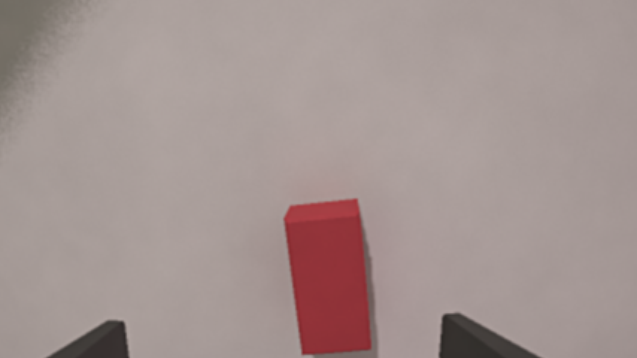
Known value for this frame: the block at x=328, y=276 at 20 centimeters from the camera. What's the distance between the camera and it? 20 centimeters
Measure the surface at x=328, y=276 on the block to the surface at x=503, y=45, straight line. 13.1 centimeters
